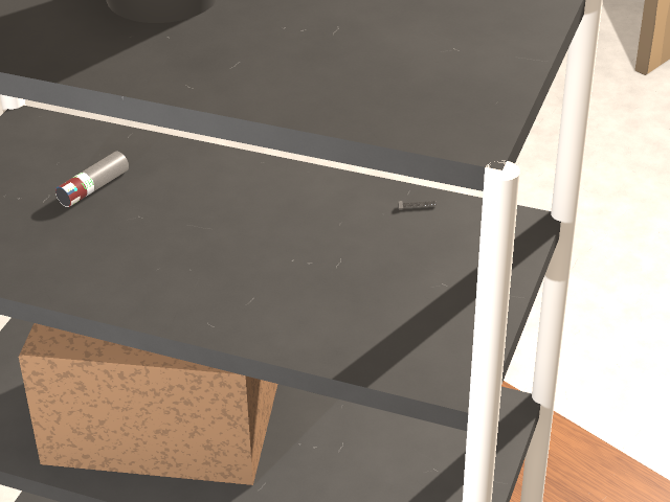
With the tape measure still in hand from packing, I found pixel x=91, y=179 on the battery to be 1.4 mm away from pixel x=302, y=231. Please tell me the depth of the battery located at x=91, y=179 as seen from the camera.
about 877 mm

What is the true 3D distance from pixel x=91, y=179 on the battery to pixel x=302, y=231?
About 138 mm, going by the photo. Is 1.4 mm a typo?

